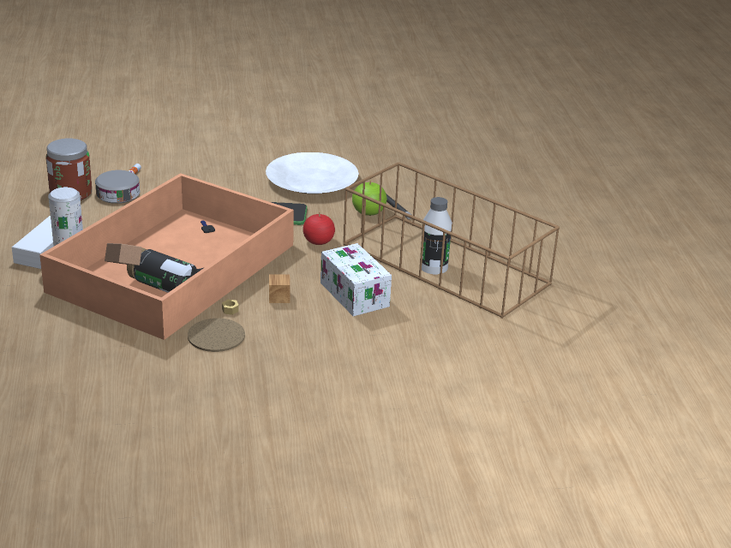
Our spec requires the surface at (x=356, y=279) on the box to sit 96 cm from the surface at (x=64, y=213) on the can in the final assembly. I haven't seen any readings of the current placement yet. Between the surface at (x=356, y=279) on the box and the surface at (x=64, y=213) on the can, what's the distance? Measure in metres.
0.52 metres
